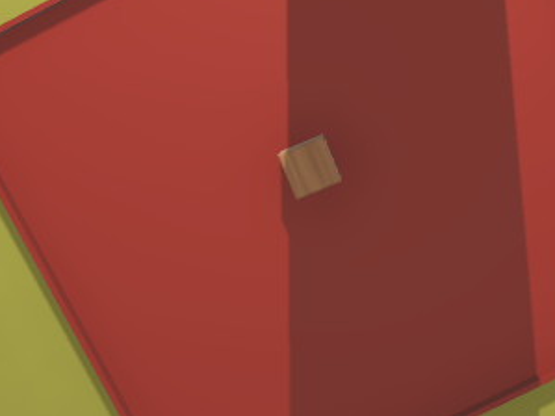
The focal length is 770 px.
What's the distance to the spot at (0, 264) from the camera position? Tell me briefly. About 17 inches.
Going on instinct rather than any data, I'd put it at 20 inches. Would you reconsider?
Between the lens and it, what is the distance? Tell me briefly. 17 inches or so.
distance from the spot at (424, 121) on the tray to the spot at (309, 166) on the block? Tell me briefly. Roughly 2.7 inches in a straight line.
